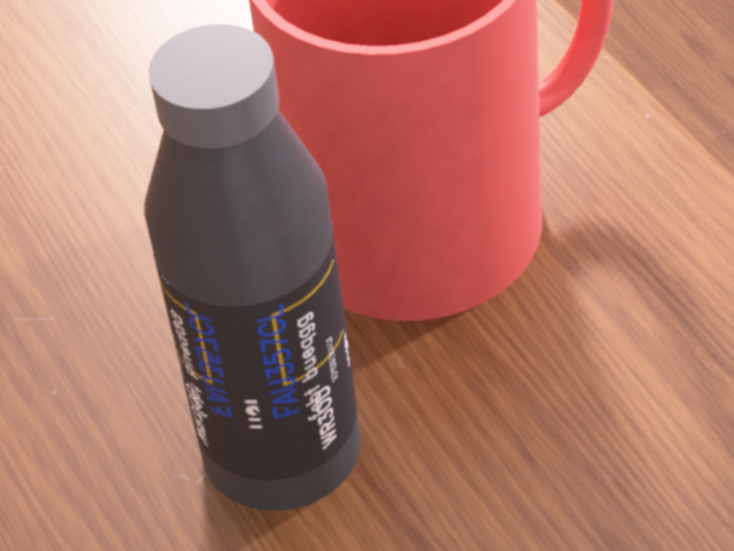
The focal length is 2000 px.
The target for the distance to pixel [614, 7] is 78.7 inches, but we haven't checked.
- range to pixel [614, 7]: 68.4 inches
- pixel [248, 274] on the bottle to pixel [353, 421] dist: 3.5 inches
